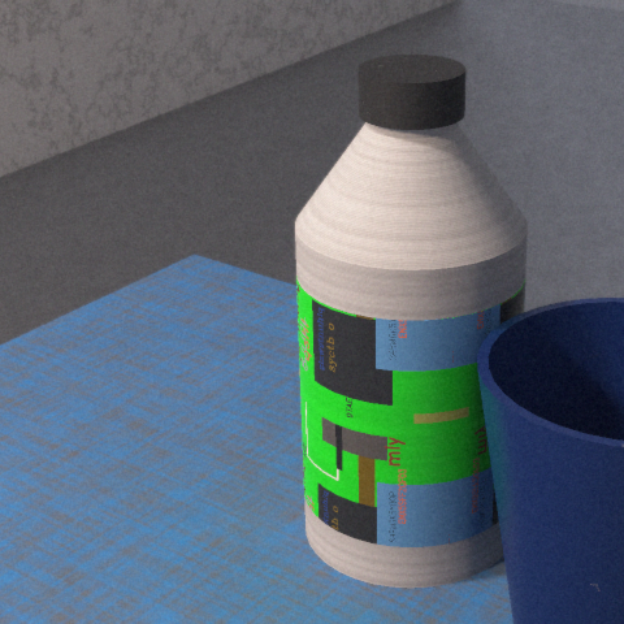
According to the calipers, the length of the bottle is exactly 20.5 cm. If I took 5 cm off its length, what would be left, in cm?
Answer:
15.5
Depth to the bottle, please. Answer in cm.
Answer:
47.6
